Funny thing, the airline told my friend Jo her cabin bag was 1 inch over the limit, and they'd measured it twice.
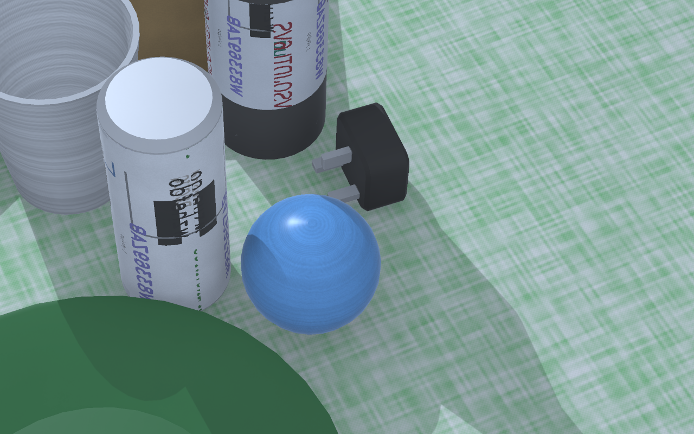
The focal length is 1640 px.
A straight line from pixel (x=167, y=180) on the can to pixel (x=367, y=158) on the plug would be 5 inches long.
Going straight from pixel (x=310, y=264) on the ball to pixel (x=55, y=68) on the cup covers 7 inches.
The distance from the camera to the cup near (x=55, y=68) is 32 inches.
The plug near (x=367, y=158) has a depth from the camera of 31 inches.
